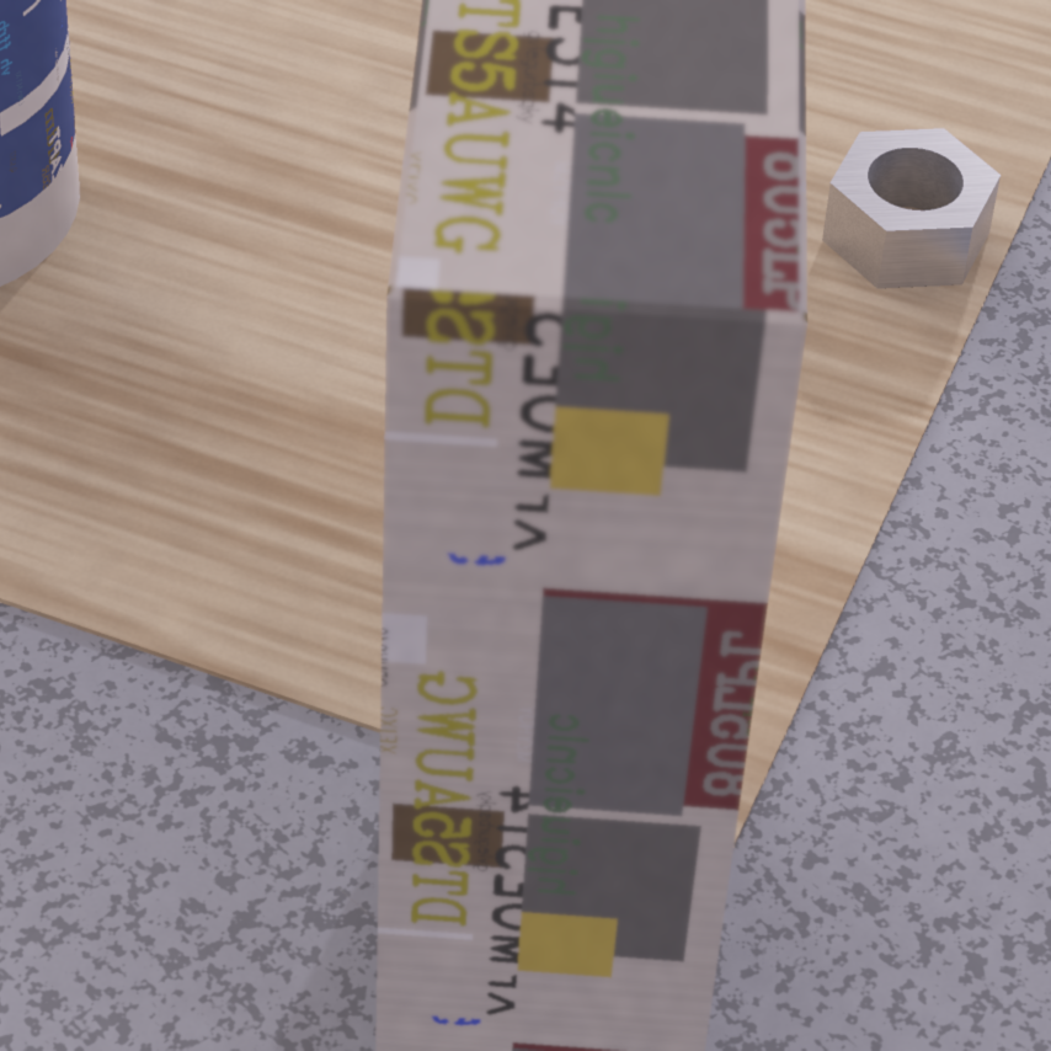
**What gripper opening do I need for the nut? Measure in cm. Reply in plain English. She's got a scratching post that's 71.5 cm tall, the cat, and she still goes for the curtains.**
The nut measures 2.8 cm across.

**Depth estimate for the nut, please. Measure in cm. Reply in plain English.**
In camera coordinates, the nut has a depth of 58.8 cm.

